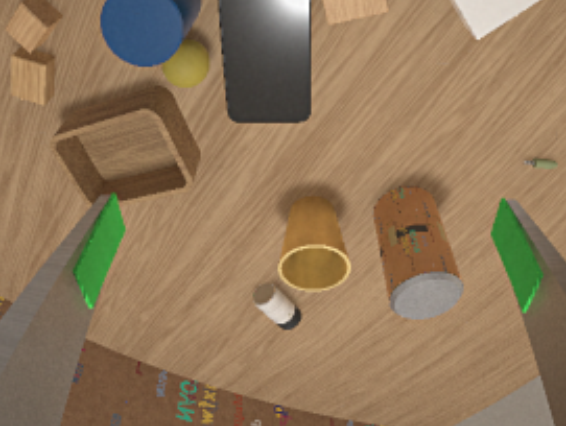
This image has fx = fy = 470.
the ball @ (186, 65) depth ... 34 centimeters
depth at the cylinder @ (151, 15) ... 28 centimeters
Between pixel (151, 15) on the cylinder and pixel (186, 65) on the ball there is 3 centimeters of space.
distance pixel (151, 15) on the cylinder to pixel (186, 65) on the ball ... 3 centimeters
